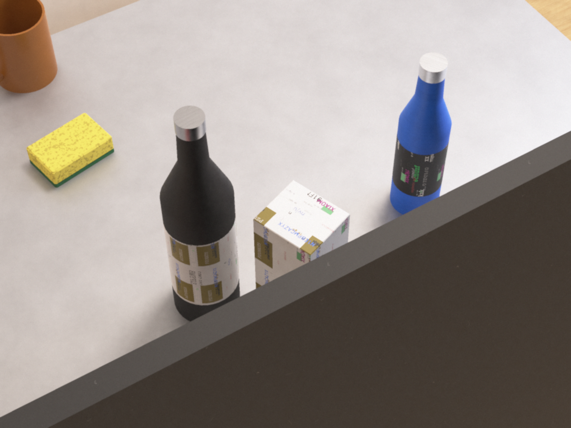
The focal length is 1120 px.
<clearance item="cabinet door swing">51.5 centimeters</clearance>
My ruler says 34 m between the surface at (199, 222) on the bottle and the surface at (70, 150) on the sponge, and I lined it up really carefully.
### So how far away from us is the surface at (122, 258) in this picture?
131.8 centimeters

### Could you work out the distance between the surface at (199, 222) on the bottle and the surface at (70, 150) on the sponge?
I think there's been a mix-up: it looks like 33.7 centimeters, not 34 m.

